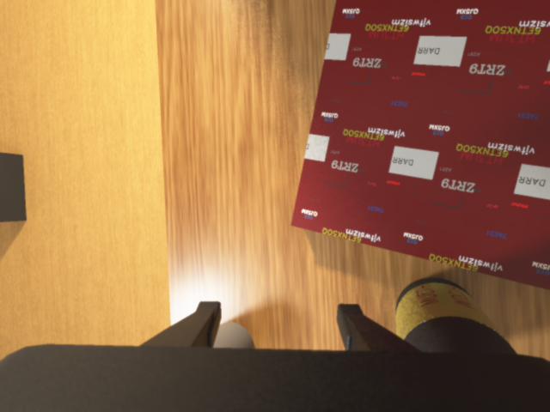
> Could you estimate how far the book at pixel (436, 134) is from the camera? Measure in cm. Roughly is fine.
19 cm
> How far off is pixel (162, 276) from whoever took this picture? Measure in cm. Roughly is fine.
143 cm
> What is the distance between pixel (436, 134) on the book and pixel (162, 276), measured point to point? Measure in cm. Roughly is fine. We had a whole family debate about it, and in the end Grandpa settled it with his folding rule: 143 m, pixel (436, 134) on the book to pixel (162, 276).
About 143 cm, going by the photo. Is 143 m a typo?
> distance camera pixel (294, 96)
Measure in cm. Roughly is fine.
24 cm
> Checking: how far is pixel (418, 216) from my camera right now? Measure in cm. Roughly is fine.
19 cm
